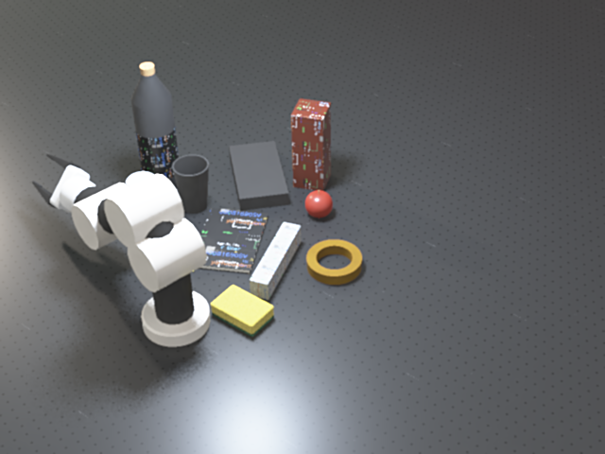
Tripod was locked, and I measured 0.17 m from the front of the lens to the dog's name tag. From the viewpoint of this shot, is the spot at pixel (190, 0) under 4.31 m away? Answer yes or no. yes
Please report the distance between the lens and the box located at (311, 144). approximately 2.22 m
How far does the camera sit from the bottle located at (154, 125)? approximately 2.18 m
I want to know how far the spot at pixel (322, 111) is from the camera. approximately 2.19 m
